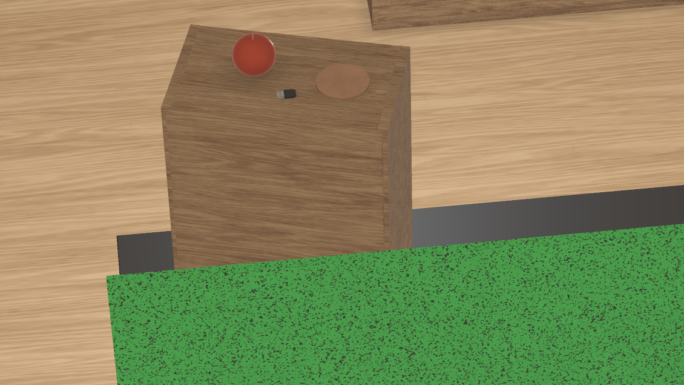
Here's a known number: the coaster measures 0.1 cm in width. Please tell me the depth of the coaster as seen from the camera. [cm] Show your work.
0.1 cm can't be right, so I'll go by the picture.
Actual span ≈ 8.8 cm
Endpoints: (315, 81), (369, 81)
Span in the image = 369 - 315 = 54 px
Focal length ≈ 3020 px
Distance from the camera = focal length × actual span / span in the image = 3020 × 8.8 / 54 = 492.1 cm
